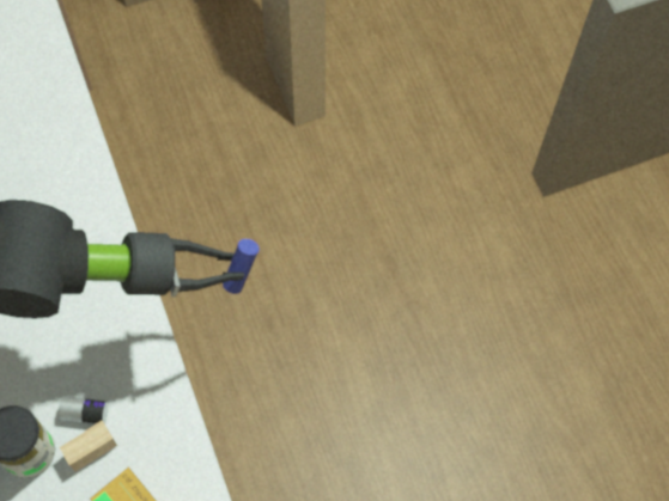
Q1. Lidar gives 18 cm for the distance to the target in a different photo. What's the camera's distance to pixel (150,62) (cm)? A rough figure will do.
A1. 299

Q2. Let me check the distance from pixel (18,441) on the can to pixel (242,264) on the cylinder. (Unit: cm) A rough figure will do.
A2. 37

